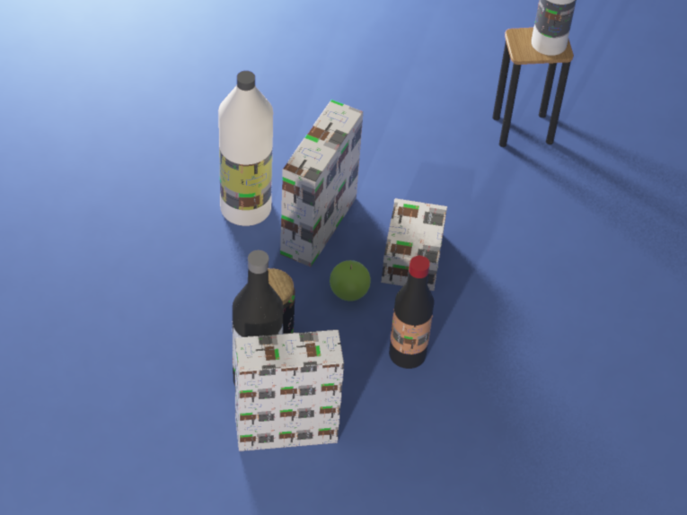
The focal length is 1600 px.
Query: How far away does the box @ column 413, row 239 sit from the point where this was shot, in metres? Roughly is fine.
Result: about 2.6 m
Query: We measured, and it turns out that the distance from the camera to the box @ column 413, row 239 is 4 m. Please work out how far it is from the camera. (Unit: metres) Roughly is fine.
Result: 4 m
